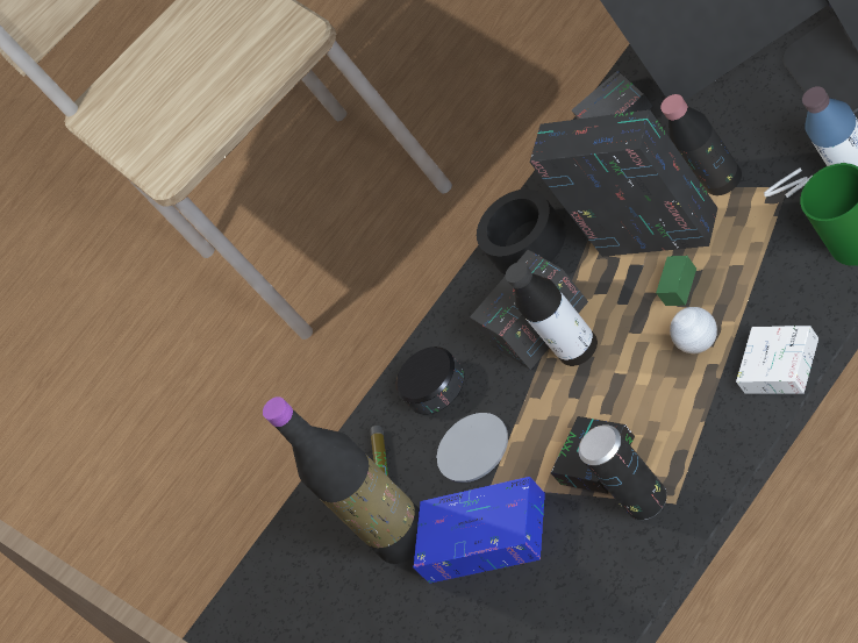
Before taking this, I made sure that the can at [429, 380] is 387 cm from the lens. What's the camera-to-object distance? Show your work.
Depth ≈ 387.0 cm (from the question)
There's nothing to calculate: the depth is 387.0 cm.
